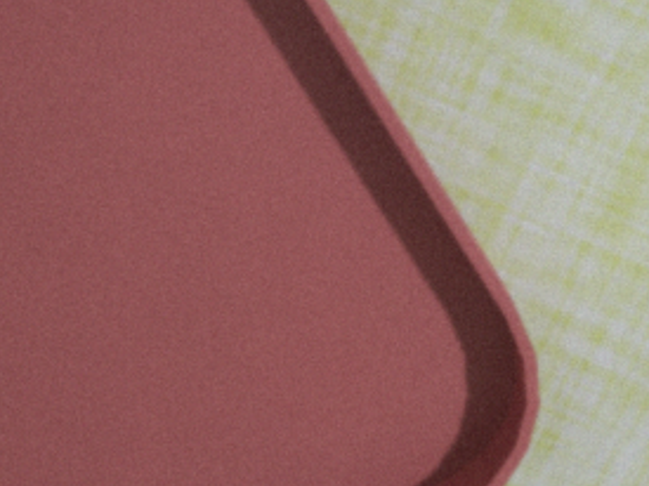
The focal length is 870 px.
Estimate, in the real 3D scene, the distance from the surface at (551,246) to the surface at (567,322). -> approx. 17 millimetres
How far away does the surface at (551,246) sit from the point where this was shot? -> approx. 180 millimetres
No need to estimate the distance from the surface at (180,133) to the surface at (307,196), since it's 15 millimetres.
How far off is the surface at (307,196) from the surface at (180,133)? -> 15 millimetres
